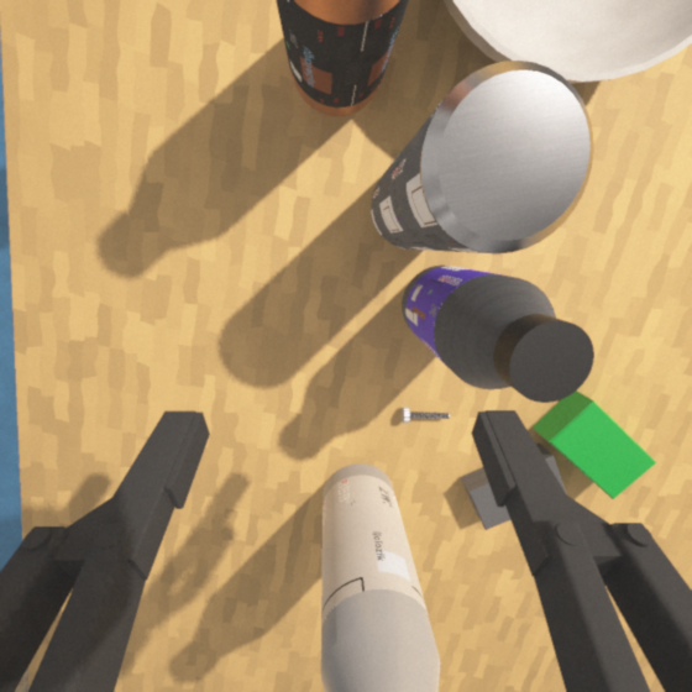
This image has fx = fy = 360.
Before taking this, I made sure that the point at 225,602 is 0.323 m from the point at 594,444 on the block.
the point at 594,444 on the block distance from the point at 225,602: 0.323 m.
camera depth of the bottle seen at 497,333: 0.14 m.
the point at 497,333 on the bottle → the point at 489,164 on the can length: 0.061 m.
